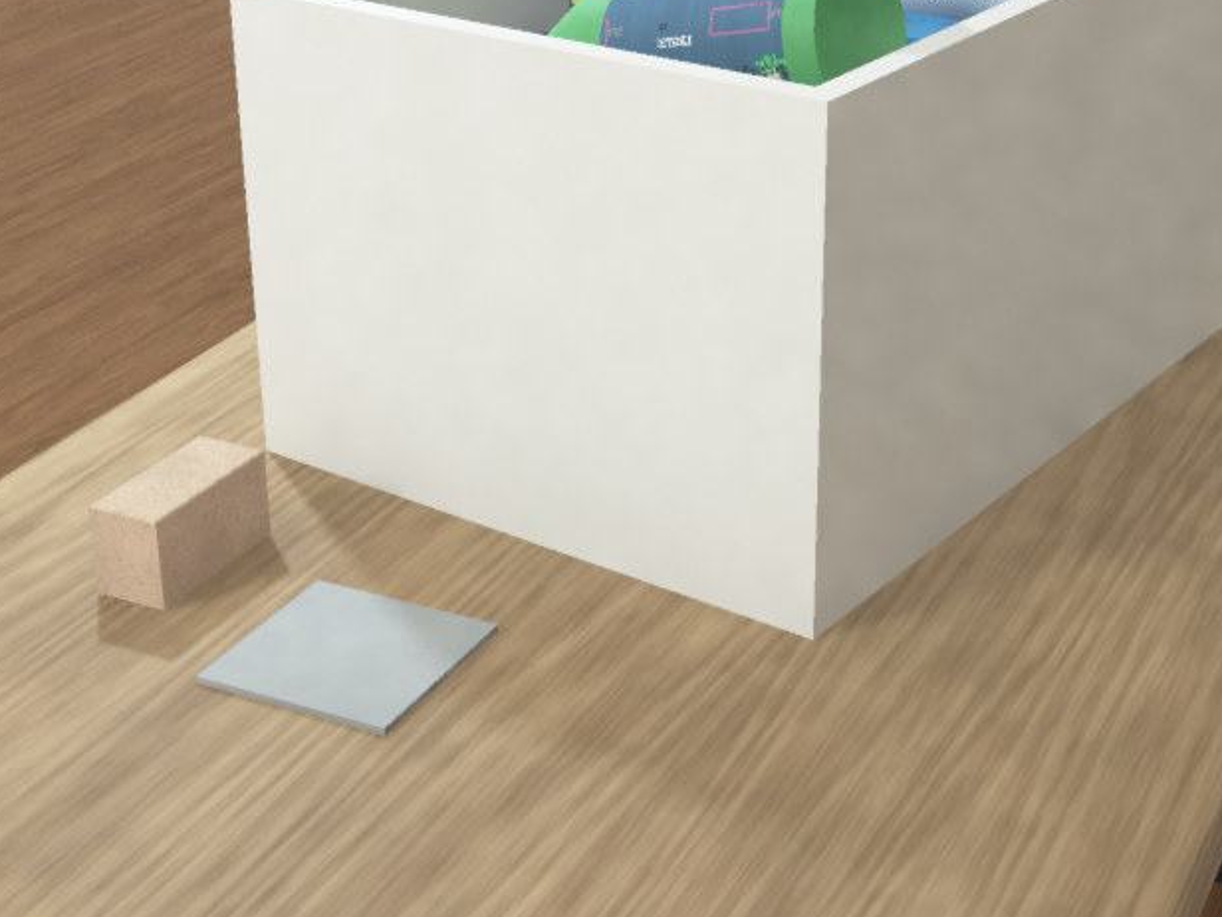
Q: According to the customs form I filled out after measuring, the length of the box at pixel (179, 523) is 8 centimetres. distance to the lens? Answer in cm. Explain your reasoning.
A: Physical span = 8.0 cm, as given
Edge pixels: (98, 576), (264, 471)
Span in the image = √((264 − 98)² + (576 − 471)²) = 196 px
Focal length ≈ 2340 px
Distance = focal length × physical span ÷ span in the image = 2340 × 8.0 ÷ 196 = 95.5 cm
